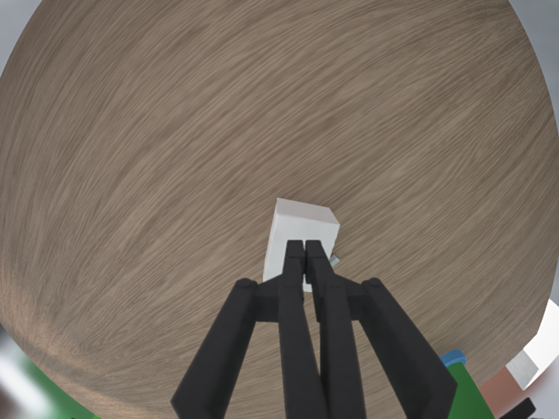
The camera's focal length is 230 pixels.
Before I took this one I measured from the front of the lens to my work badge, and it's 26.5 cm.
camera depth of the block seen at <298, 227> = 12.9 cm
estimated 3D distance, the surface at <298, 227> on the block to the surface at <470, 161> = 16.5 cm
